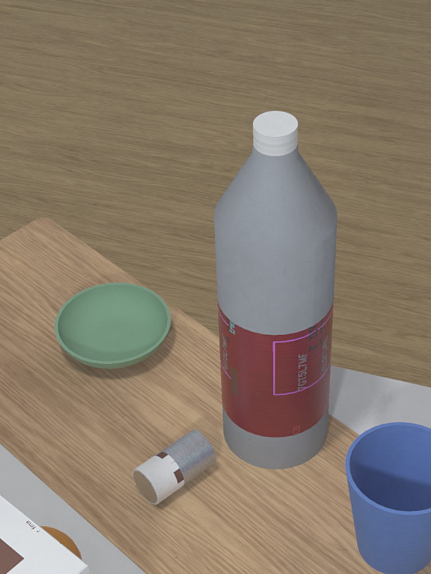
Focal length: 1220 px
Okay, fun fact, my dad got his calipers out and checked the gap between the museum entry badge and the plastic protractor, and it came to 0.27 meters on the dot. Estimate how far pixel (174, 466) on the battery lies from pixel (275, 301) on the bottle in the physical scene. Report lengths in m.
0.179 m

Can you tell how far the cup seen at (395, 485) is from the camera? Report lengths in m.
0.938 m

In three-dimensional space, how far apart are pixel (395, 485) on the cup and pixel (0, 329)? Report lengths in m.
0.402 m

